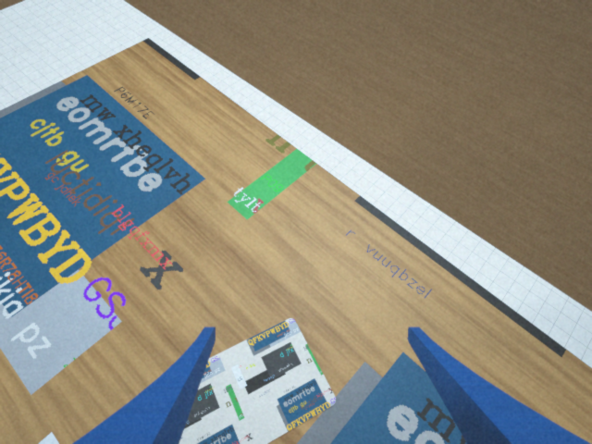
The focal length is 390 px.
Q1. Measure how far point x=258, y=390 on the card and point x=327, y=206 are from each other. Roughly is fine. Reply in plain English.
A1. The vector from point x=258, y=390 on the card to point x=327, y=206 has a length of 13 centimetres.

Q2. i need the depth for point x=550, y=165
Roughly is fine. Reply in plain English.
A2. The z-distance from the camera to point x=550, y=165 is 148 centimetres.

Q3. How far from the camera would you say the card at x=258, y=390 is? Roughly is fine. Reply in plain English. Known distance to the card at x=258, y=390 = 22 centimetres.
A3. The camera depth at the card at x=258, y=390 is 22 centimetres.

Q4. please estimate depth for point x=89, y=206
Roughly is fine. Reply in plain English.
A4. The range from the camera to point x=89, y=206 is 28 centimetres.

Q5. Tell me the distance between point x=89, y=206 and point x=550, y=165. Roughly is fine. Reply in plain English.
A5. From point x=89, y=206 to point x=550, y=165 it is 166 centimetres.

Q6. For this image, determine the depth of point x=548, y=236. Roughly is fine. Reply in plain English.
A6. Relative to the camera, point x=548, y=236 sits at a depth of 132 centimetres.

